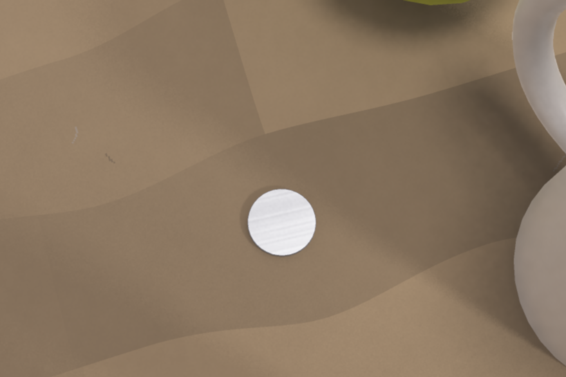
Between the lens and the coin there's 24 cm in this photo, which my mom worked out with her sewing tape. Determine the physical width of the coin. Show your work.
Depth ~ 24.0 cm, as given
Opposite edges: (247, 222), (315, 222)
Size in pixels = 315 - 247 = 68 px
Focal length ~ 1070 px
Actual size = depth * size in pixels / focal length = 24.0 * 68 / 1070 = 1.5 cm
